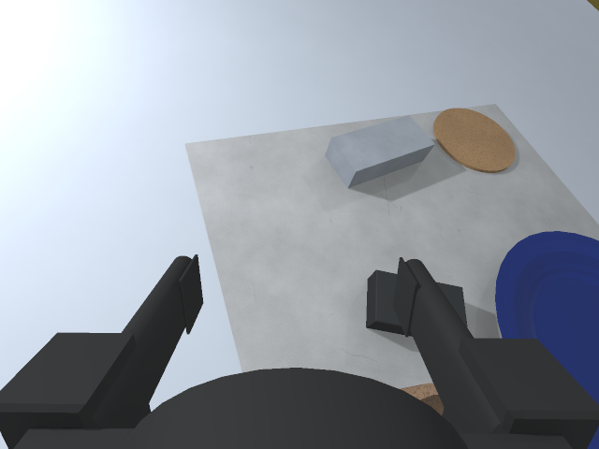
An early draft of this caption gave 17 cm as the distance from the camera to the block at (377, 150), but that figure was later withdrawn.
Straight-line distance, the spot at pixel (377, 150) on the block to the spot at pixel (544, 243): 17.9 cm.
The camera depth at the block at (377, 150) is 32.3 cm.
